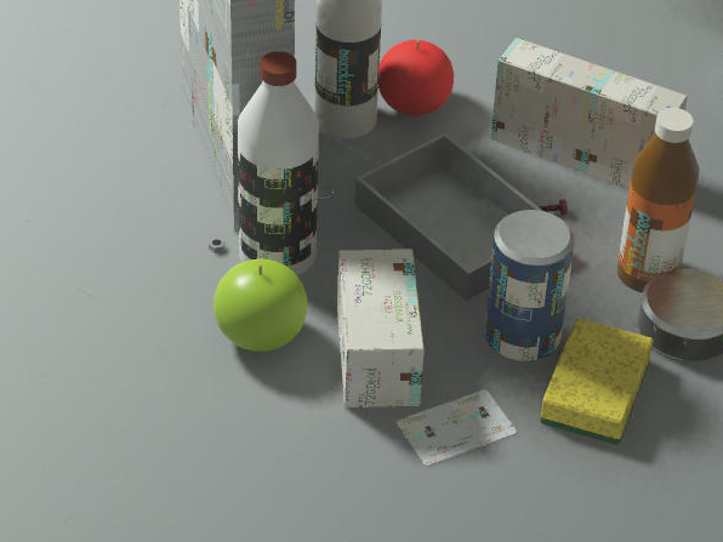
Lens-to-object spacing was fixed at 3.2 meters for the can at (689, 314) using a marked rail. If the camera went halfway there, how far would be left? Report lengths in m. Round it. 1.6 meters.
